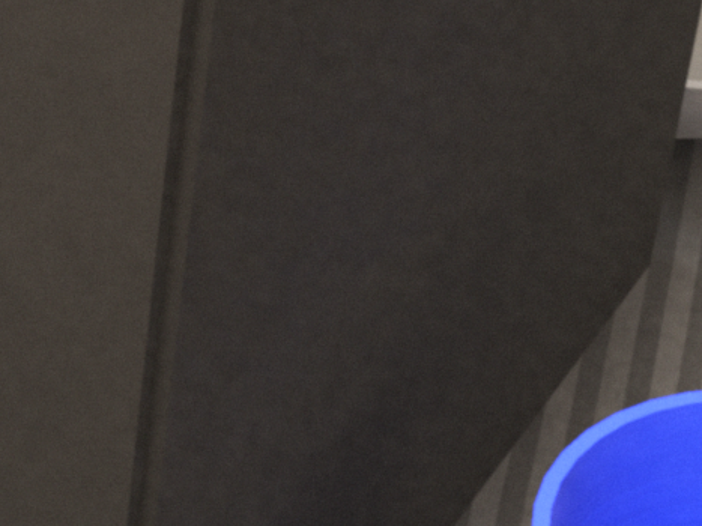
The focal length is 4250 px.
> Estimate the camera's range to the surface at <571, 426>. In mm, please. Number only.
931
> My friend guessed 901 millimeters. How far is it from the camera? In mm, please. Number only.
931
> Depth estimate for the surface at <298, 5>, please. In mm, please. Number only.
685
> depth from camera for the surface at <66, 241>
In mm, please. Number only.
684
